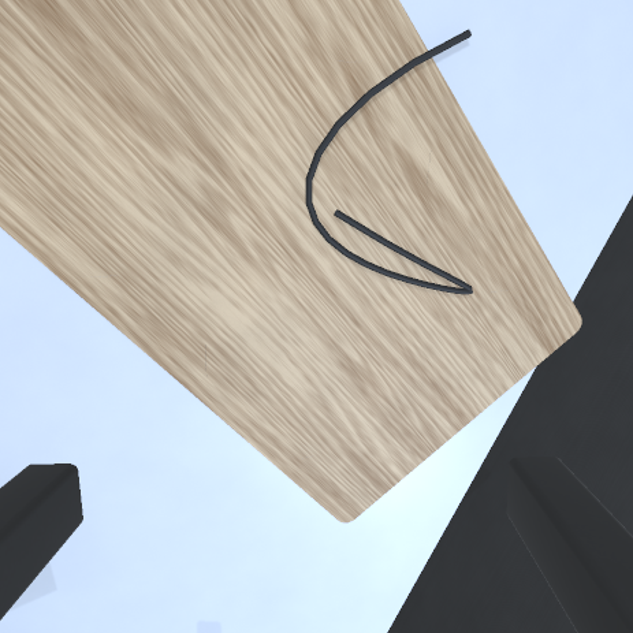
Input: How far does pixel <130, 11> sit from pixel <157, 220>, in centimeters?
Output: 9.6 centimeters
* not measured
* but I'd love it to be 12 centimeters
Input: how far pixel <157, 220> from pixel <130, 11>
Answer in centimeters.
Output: 9.6 centimeters
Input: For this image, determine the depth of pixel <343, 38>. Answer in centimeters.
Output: 28.8 centimeters
